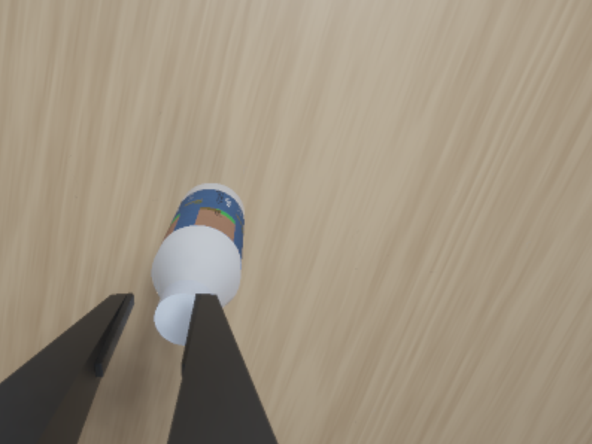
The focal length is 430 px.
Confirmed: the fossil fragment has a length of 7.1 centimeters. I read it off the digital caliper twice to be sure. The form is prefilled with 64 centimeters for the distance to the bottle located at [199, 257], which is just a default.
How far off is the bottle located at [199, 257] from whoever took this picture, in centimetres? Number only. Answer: 23.6
